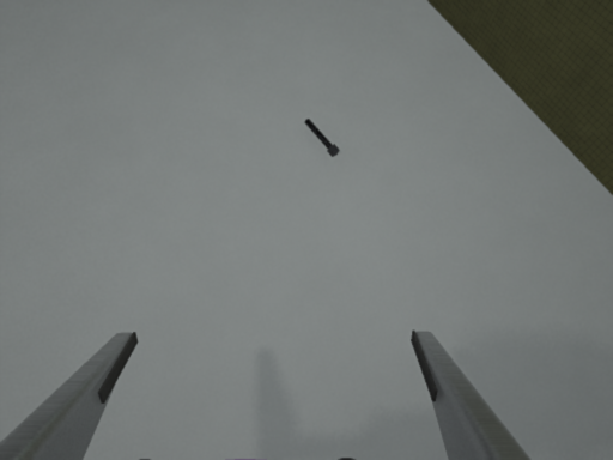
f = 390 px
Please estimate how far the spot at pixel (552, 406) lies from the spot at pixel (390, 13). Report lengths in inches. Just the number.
14

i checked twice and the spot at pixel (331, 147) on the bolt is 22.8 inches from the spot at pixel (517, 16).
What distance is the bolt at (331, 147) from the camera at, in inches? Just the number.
10.6

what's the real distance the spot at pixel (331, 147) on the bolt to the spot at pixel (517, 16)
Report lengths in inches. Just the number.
22.8

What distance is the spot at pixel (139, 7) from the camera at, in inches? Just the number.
13.9

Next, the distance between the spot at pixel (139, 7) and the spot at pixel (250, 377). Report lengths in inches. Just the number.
13.2

